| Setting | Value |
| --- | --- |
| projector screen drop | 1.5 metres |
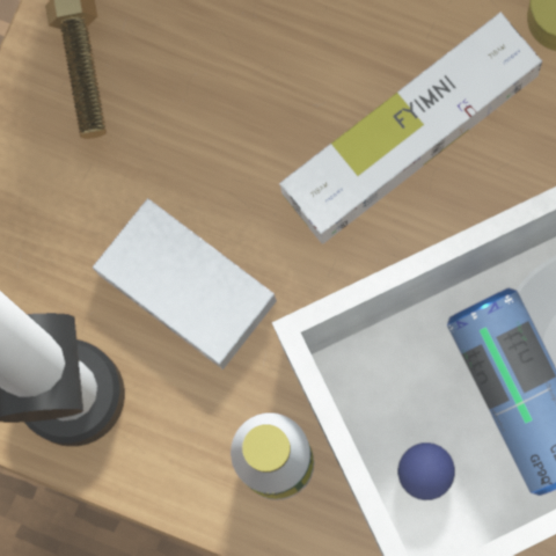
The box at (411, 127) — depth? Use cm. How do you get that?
Real span ≈ 5.0 cm
Edges: (389, 98), (433, 155)
Span in the image = √((433 − 389)² + (155 − 98)²) = 72 px
Focal length ≈ 1880 px
Depth = focal length × real span / span in the image = 1880 × 5.0 / 72 = 130.6 cm
